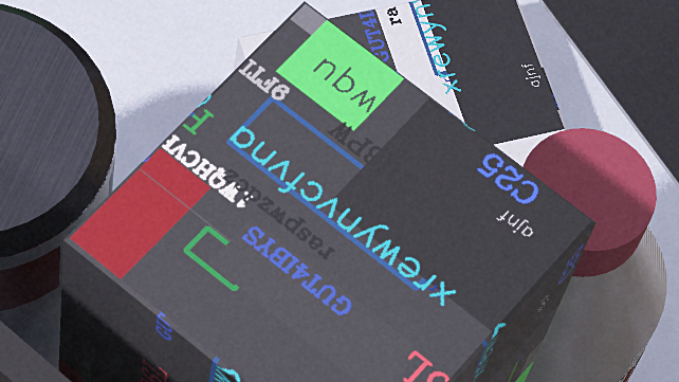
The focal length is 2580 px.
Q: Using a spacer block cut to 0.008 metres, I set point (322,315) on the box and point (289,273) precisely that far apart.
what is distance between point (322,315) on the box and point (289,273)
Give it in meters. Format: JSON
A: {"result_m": 0.008}
